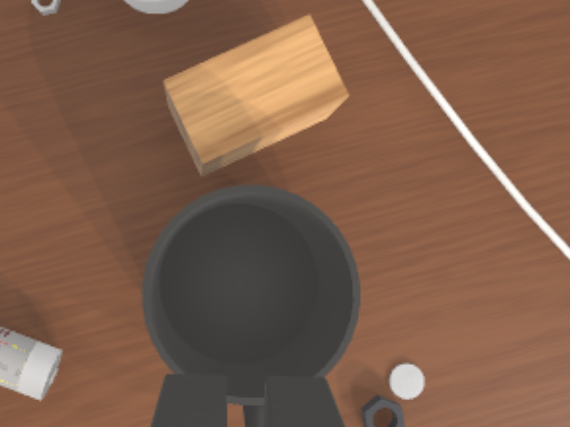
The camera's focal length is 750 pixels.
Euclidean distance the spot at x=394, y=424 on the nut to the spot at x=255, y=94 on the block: 18.5 cm
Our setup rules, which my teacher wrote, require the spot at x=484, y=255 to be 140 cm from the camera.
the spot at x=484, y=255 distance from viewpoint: 41.1 cm
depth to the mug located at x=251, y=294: 39.1 cm
